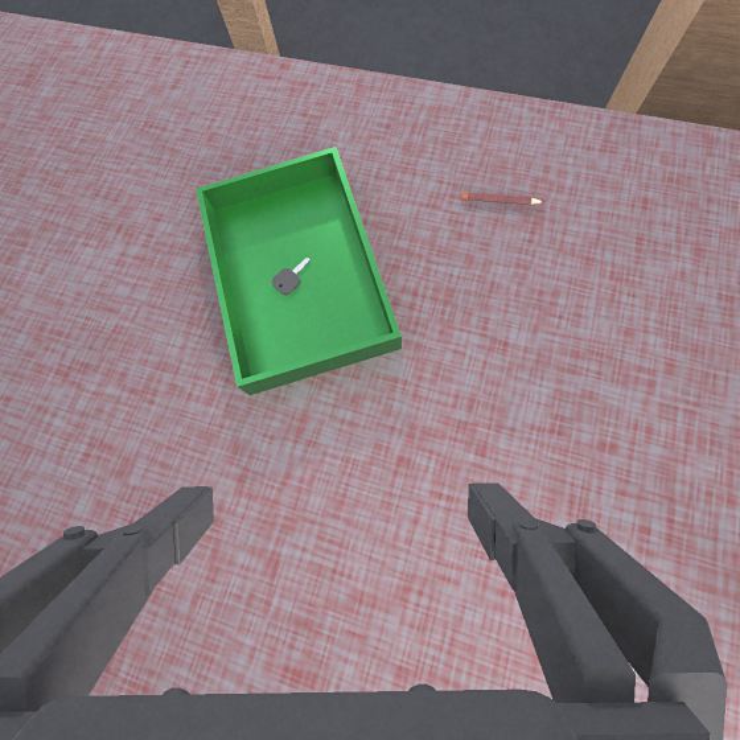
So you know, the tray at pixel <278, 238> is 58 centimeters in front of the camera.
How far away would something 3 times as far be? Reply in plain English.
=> That comes to 174 centimeters.
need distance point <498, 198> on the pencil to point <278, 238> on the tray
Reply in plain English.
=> The 3D distance between point <498, 198> on the pencil and point <278, 238> on the tray comes to 30.3 centimeters.
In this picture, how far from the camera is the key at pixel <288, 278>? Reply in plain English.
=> The camera is separated from the key at pixel <288, 278> by 55.6 centimeters.
